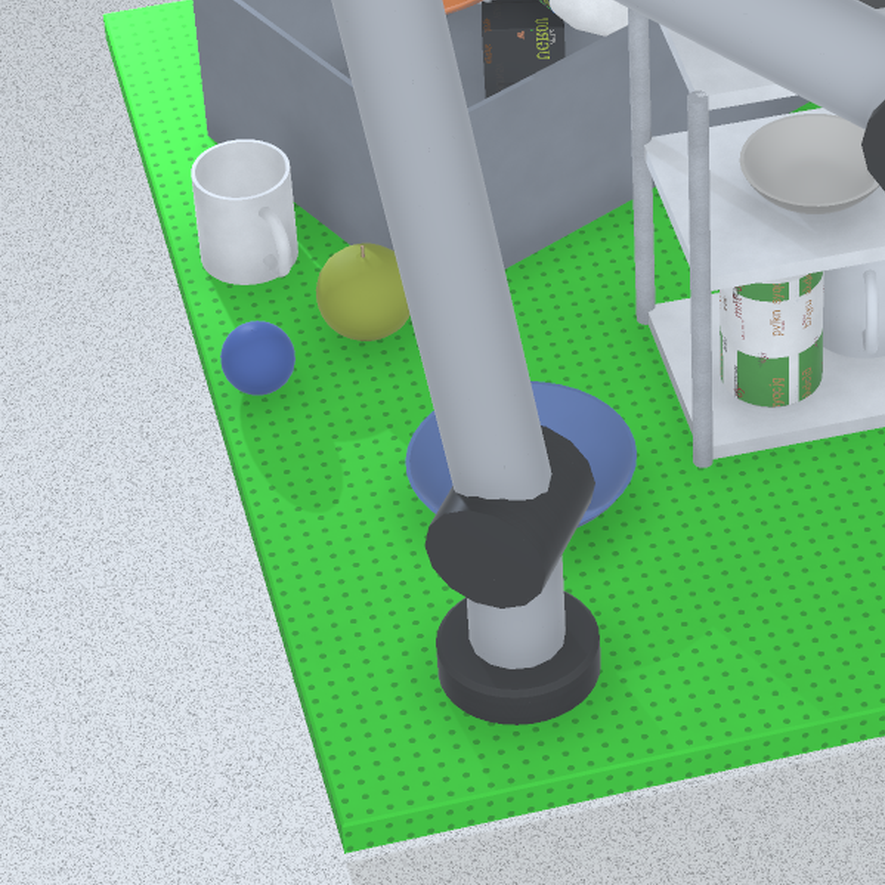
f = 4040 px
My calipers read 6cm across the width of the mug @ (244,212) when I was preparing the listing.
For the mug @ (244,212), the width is 6cm.
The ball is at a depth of 246cm.
